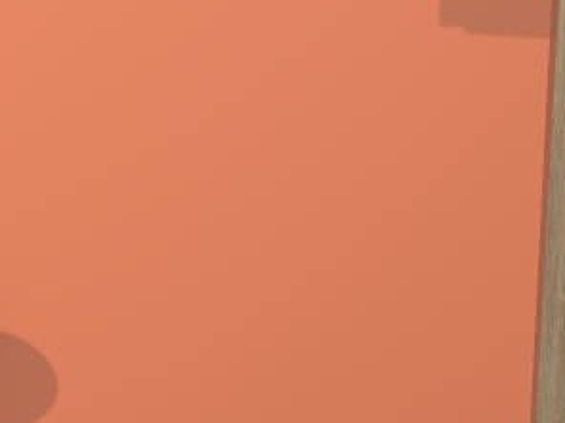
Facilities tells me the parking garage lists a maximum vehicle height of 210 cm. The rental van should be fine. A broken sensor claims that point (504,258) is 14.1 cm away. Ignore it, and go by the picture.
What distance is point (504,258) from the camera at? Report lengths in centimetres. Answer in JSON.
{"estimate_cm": 27.7}
